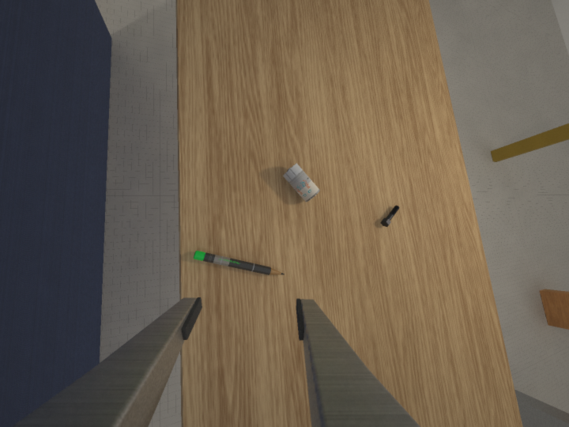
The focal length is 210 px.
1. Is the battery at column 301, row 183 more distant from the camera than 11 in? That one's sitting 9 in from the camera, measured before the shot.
Nope
